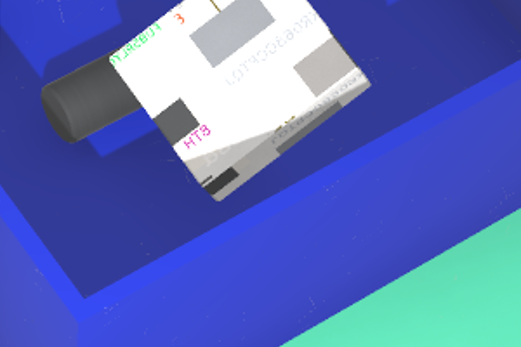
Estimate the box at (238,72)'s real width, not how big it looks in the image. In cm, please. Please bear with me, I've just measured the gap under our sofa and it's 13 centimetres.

Probably around 8 centimetres.

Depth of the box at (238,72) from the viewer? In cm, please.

113 centimetres or so.

